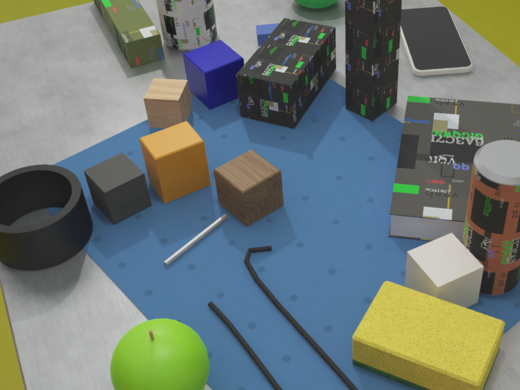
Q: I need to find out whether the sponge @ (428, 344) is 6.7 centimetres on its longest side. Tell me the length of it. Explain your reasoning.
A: Depth ≈ 59.6 cm
Edges: (363, 317), (492, 367)
Size in pixels = sqrt((492 - 363)^2 + (367 - 317)^2) = 138 px
Focal length ≈ 780 px
True size = depth * size in pixels / focal length = 59.6 * 138 / 780 = 10.5 cm
